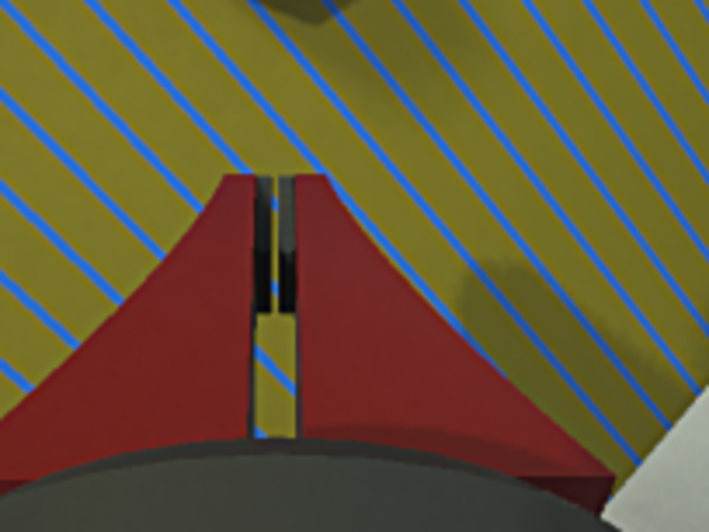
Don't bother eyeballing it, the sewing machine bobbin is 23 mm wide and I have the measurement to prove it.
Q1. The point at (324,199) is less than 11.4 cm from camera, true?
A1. No

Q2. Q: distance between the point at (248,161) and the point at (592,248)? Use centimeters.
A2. 12.5

